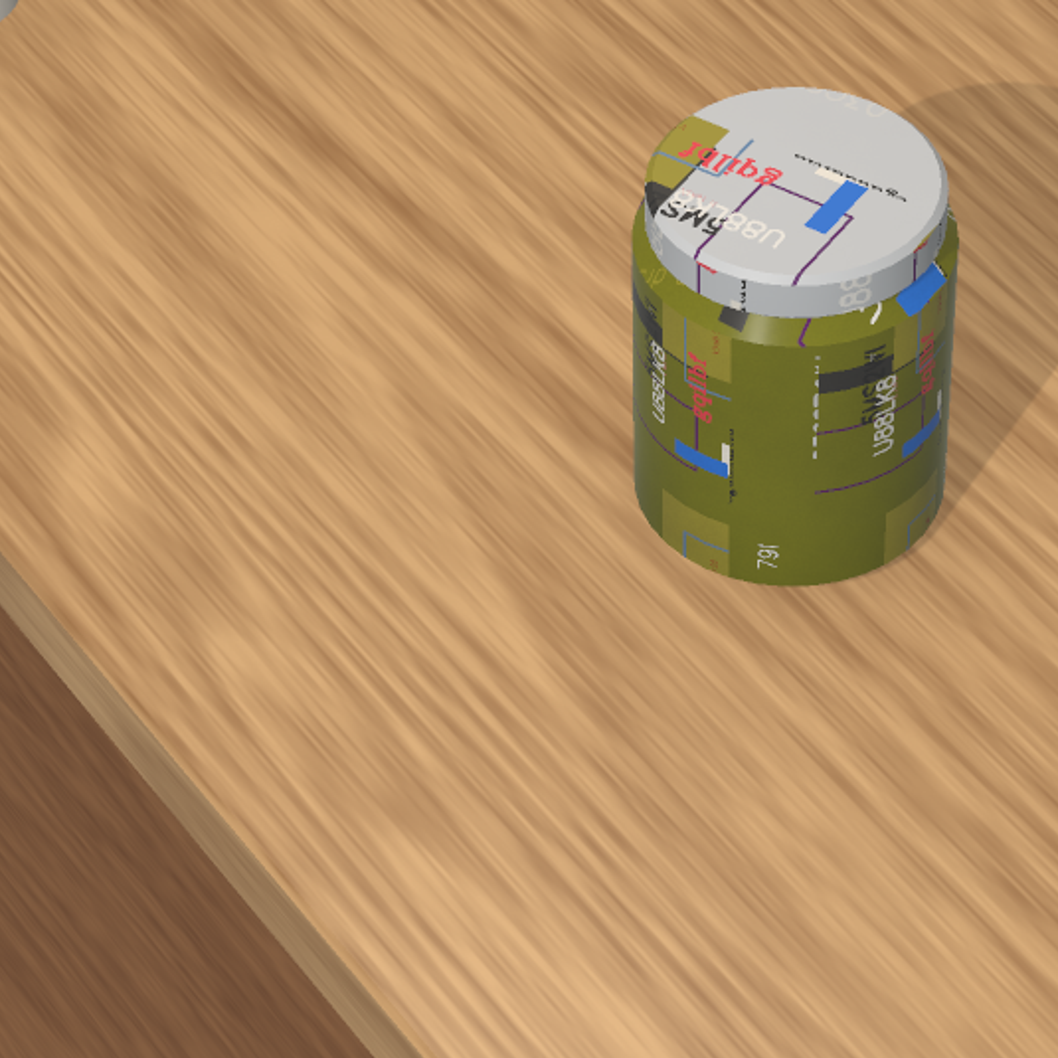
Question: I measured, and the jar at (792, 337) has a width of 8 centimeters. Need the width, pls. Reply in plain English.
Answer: You said it's 8 centimeters.

